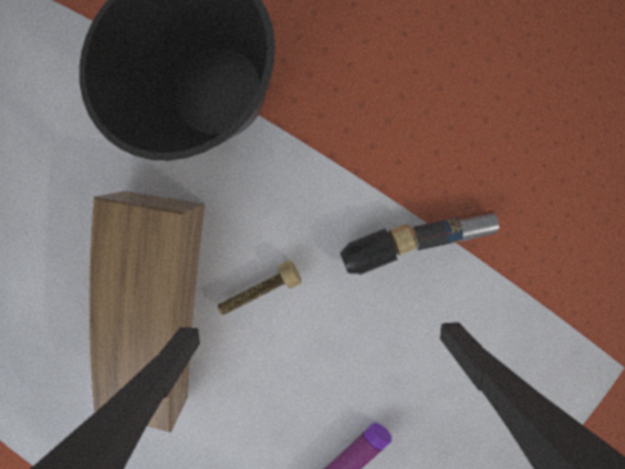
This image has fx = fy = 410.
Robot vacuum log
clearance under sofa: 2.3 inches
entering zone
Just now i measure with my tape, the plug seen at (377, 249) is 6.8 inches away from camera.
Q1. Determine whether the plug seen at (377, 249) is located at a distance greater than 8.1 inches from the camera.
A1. nope

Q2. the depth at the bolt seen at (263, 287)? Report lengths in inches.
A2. 7.2

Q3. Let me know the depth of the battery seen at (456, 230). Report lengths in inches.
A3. 6.9

